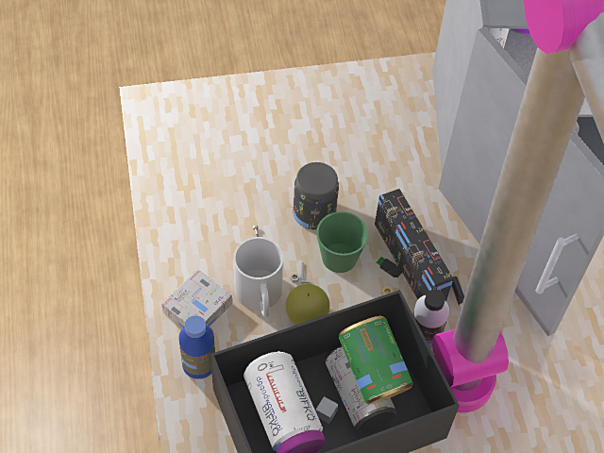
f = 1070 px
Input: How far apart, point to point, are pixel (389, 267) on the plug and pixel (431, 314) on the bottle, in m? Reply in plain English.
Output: Close to 0.16 m.
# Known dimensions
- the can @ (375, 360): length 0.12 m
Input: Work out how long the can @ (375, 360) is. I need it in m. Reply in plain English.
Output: It's 0.12 m long.
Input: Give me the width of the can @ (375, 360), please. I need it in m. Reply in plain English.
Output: 0.08 m wide.
